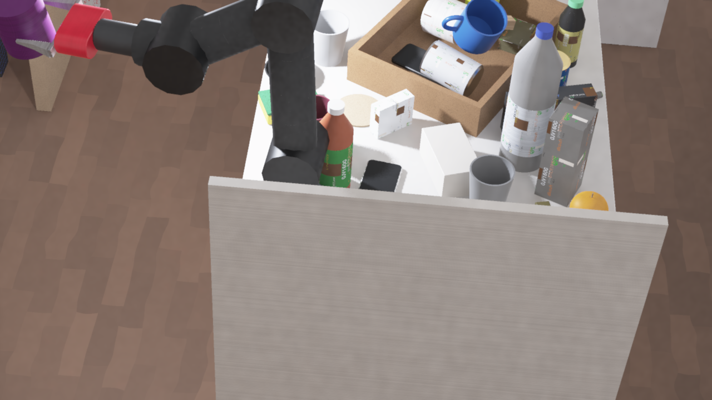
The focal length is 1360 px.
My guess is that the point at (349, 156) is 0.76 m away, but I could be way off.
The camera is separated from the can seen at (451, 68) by 2.67 m.
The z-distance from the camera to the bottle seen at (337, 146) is 2.41 m.
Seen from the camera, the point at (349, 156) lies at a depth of 2.45 m.
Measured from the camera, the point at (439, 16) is 2.79 m away.
